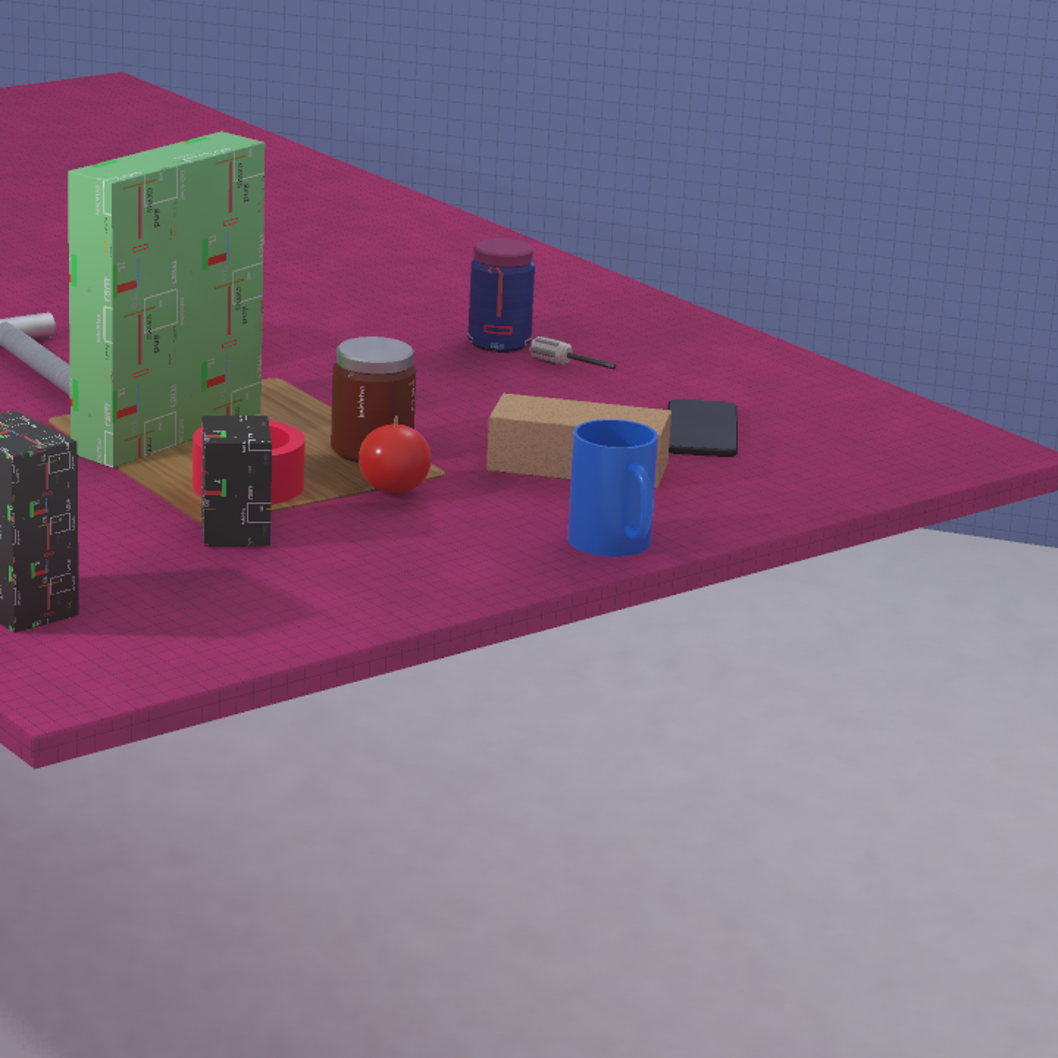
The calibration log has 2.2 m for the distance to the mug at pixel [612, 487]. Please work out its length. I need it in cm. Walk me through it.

Distance ≈ 220.0 cm (from the question)
Edges: (608, 556), (616, 420)
Apparent span = √((616 - 608)² + (556 - 420)²) = 136 px
Focal length ≈ 3120 px
Actual span = distance × apparent span / focal length = 220.0 × 136 / 3120 = 9.6 cm
